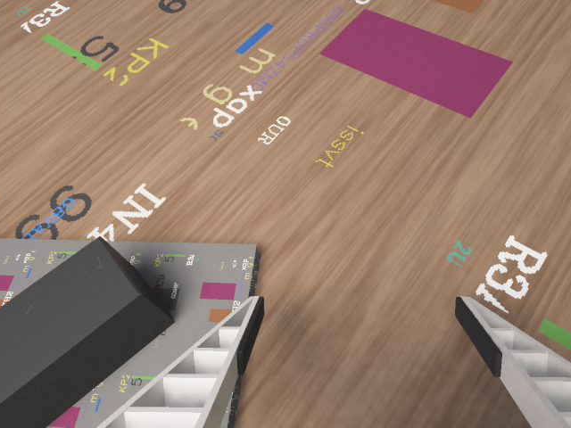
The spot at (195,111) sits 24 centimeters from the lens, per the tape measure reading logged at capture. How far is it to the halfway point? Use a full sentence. It works out to 12 centimeters.
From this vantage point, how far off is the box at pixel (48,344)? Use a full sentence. The camera sees the box at pixel (48,344) at a depth of 14.1 centimeters.
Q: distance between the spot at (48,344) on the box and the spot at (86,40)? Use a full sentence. The straight-line distance between the spot at (48,344) on the box and the spot at (86,40) is 21.4 centimeters.
